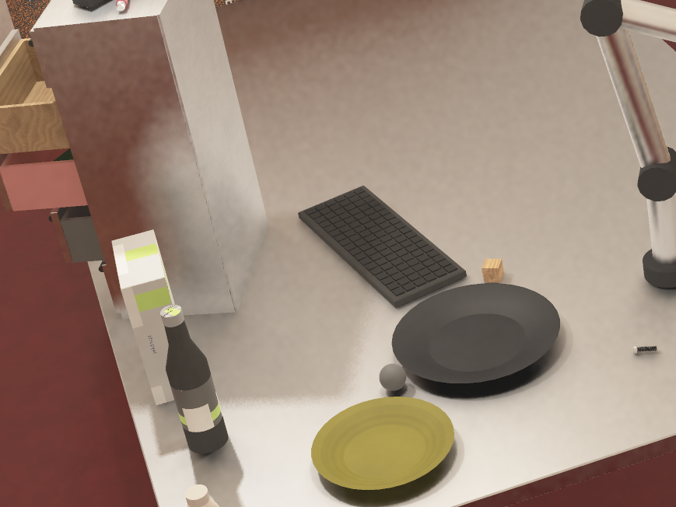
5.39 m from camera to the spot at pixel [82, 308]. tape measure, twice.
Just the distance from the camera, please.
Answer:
Using the given value, 5.39 m.
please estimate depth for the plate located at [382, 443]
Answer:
The camera is 3.09 m from the plate located at [382, 443].
